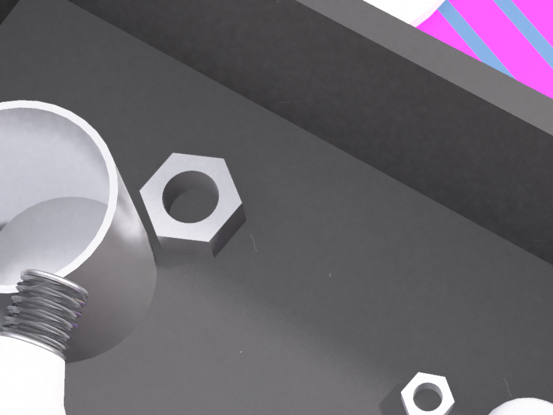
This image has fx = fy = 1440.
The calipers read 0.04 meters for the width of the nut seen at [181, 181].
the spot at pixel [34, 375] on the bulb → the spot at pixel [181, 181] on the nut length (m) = 0.165
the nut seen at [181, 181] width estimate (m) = 0.04
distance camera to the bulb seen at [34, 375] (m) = 0.51
